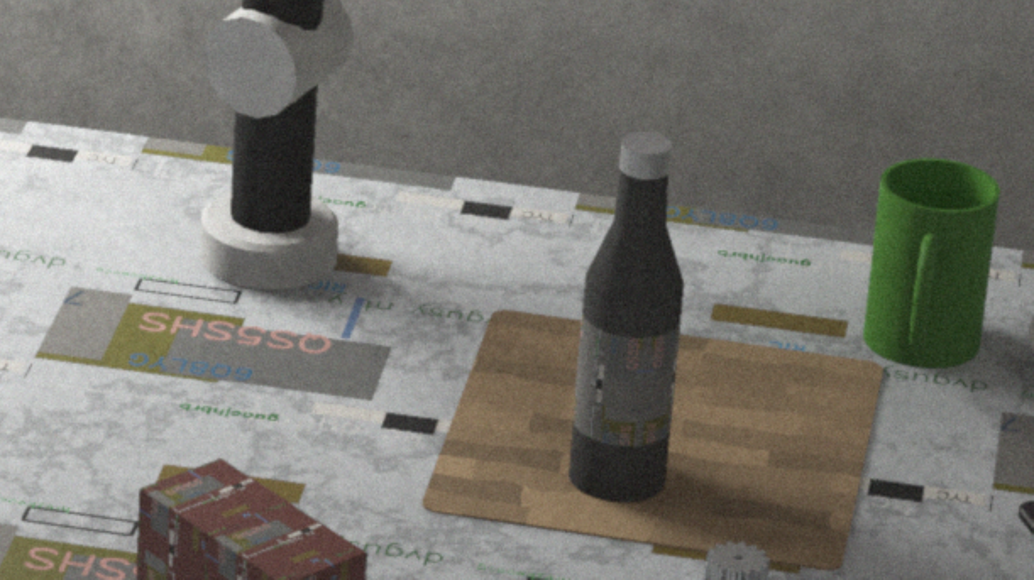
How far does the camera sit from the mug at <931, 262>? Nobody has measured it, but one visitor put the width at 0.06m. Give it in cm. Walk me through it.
Actual size ≈ 7.6 cm
Edges: (871, 256), (989, 270)
Size in pixels = √((989 − 871)² + (270 − 256)²) = 119 px
Focal length ≈ 4750 px
Depth = focal length × actual size ÷ size in pixels = 4750 × 7.6 ÷ 119 = 303.4 cm
